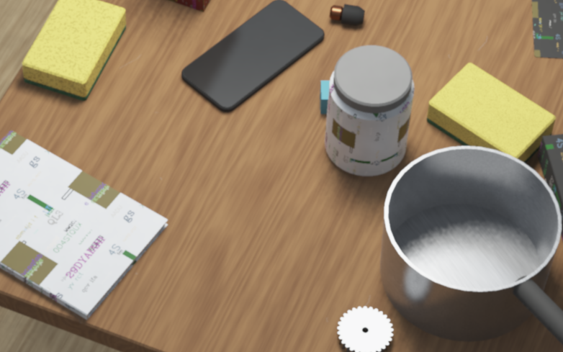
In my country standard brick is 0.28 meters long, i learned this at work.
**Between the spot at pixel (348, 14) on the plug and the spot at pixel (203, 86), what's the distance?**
0.18 meters

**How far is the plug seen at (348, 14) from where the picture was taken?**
2.13 meters

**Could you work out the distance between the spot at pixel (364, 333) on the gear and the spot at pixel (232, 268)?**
0.15 meters

